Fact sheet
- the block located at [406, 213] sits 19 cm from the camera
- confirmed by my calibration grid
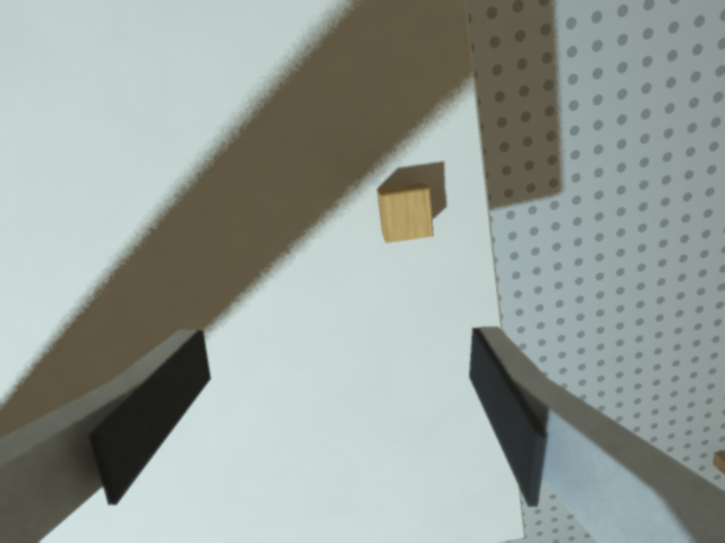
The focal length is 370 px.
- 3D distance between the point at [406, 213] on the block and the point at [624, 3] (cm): 98
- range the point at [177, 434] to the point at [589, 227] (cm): 103
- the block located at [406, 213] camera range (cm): 19
